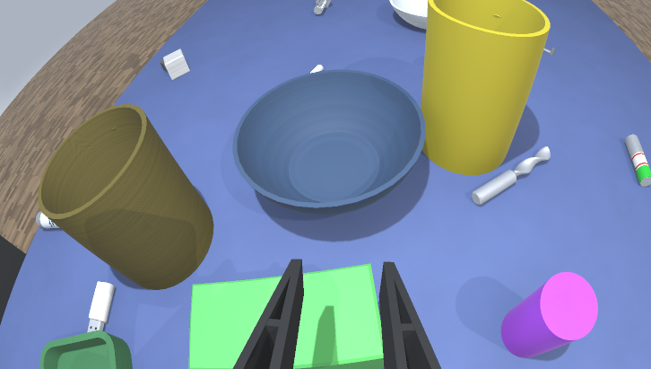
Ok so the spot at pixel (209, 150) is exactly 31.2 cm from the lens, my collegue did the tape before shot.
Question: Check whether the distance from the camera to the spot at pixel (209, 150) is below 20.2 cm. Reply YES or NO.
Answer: NO

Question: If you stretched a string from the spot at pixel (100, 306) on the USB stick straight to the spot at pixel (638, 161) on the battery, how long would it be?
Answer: 50.6 cm

